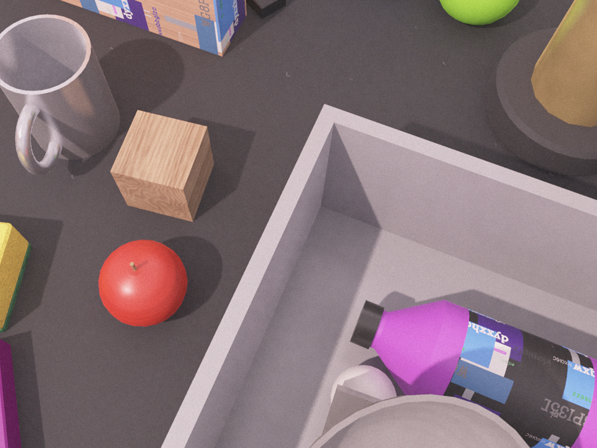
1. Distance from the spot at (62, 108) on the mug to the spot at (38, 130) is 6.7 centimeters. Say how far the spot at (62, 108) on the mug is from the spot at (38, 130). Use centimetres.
6.7 centimeters
